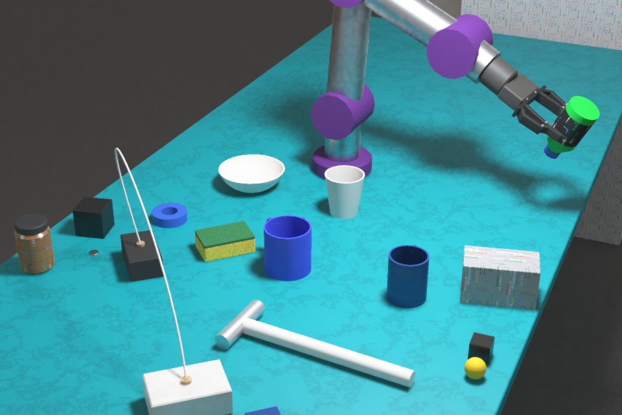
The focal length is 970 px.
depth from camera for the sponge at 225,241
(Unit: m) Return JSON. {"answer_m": 1.74}
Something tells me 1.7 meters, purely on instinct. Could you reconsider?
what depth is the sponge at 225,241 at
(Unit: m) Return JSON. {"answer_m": 1.74}
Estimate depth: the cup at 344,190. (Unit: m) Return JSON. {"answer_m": 1.84}
